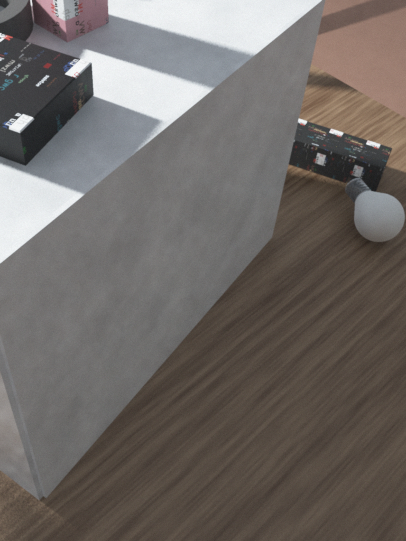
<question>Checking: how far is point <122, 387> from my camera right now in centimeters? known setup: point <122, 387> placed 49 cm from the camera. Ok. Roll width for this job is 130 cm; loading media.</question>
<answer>49 centimeters</answer>
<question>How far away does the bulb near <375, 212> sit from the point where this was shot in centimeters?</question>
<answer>62.1 centimeters</answer>
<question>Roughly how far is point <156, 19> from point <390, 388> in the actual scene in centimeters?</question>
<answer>34.1 centimeters</answer>
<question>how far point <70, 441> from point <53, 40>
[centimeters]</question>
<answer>26.2 centimeters</answer>
